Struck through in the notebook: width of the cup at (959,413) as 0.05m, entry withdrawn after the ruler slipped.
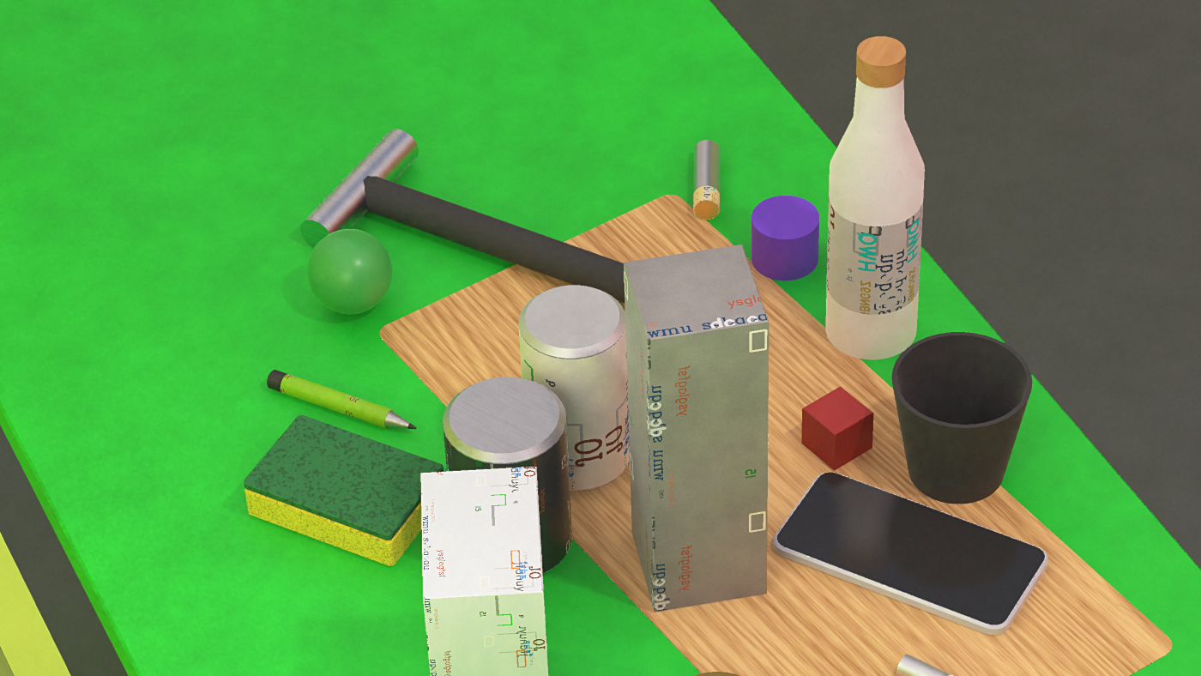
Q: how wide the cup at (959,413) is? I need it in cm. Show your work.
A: Distance ≈ 203.2 cm
Edge pixels: (894, 396), (1016, 435)
Span in the image = √((1016 − 894)² + (435 − 396)²) = 128 px
Focal length ≈ 3320 px
Physical span = distance × span in the image / focal length = 203.2 × 128 / 3320 = 7.8 cm
